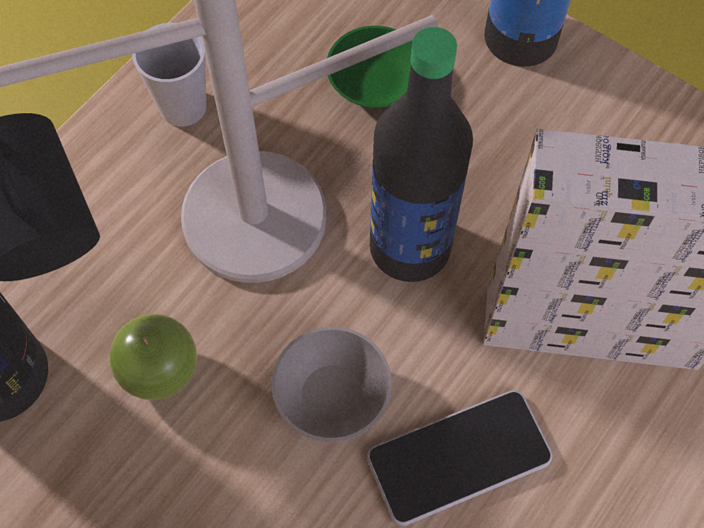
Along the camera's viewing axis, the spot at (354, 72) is 103 centimetres out.
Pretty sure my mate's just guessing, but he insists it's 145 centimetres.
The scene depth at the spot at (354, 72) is 103 centimetres.
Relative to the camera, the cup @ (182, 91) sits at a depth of 94 centimetres.
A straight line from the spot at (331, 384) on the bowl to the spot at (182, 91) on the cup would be 30 centimetres long.
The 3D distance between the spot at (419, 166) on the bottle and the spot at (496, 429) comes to 25 centimetres.
